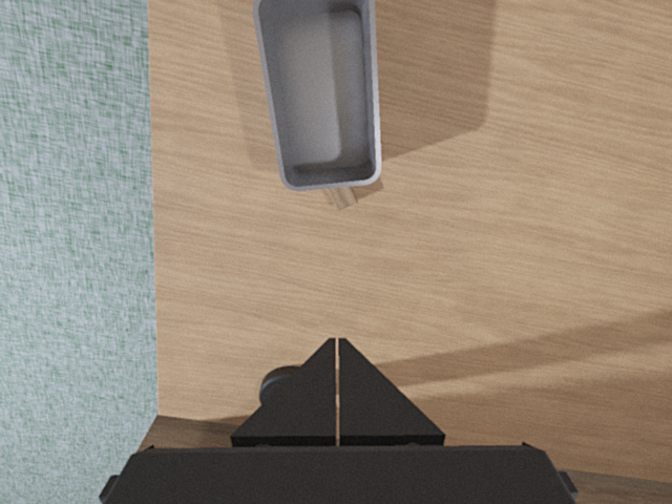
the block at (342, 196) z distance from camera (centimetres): 34
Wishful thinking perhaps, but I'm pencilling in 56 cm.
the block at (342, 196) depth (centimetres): 34
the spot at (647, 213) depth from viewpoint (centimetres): 38
